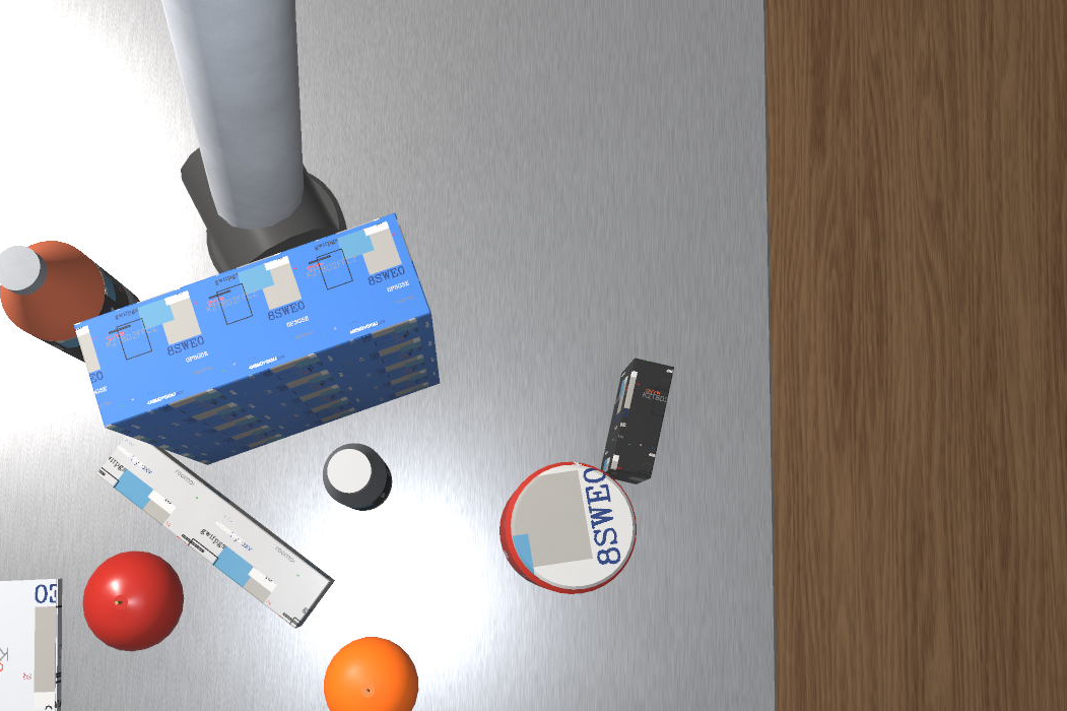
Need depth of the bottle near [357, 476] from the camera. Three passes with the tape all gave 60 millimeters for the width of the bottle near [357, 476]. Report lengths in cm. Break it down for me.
Physical size ≈ 6.0 cm (from the question)
Edges: (335, 499), (379, 456)
Size in pixels = √((379 - 335)² + (499 - 456)²) = 62 px
Focal length ≈ 1150 px
Distance from the camera = focal length × physical size / size in pixels = 1150 × 6.0 / 62 = 111.3 cm
